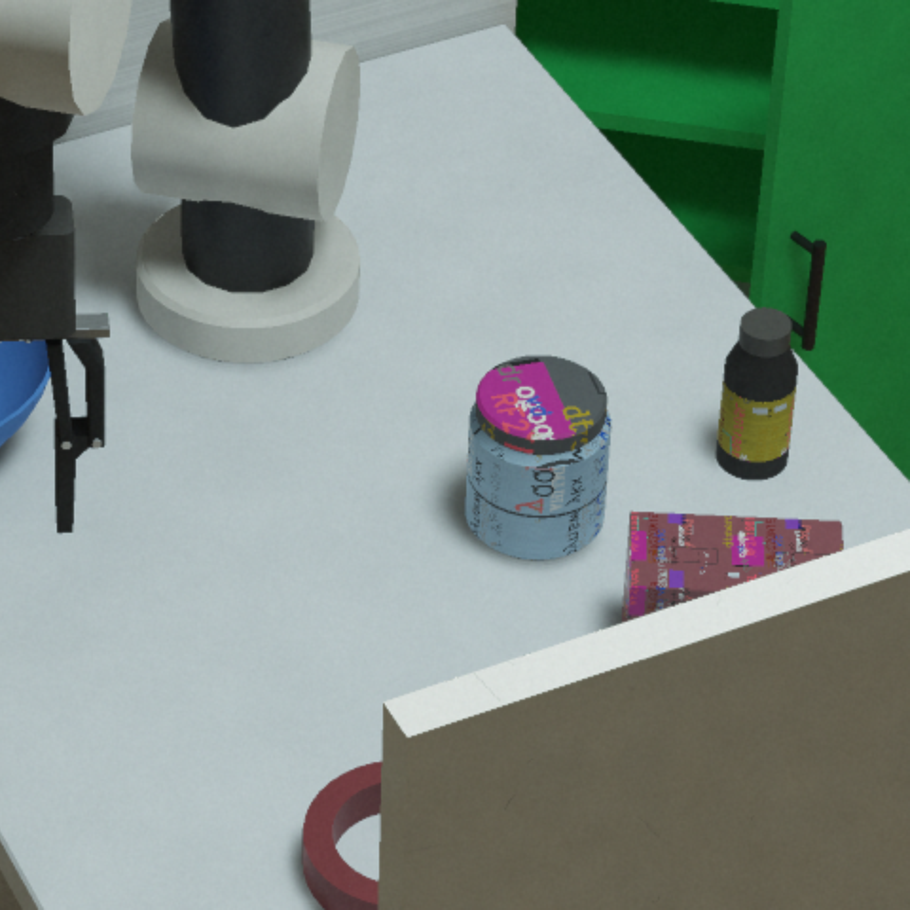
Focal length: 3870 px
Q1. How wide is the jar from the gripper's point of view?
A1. 0.08 m

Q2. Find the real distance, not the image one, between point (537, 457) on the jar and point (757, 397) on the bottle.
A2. Approximately 0.15 m.

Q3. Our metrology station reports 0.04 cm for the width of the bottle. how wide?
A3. It looks closer to 0.04 m, so I'd double-check that 0.04 cm.

